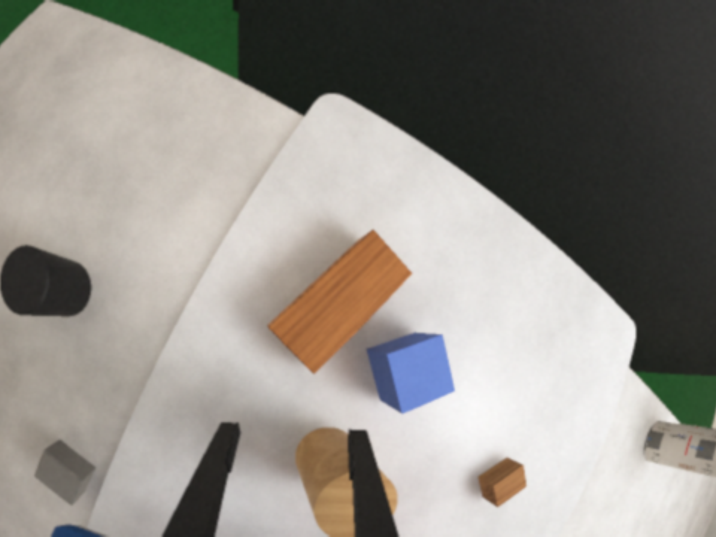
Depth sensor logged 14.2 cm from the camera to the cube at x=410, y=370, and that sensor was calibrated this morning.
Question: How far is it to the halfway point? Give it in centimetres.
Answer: It works out to 7.1 cm.

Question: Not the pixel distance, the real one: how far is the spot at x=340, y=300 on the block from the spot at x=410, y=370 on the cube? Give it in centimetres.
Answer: It comes to 4.2 cm.

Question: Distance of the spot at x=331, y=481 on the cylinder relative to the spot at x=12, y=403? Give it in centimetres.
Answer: It comes to 16.9 cm.

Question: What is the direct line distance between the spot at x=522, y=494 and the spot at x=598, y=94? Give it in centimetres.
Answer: Straight line: 40 cm.

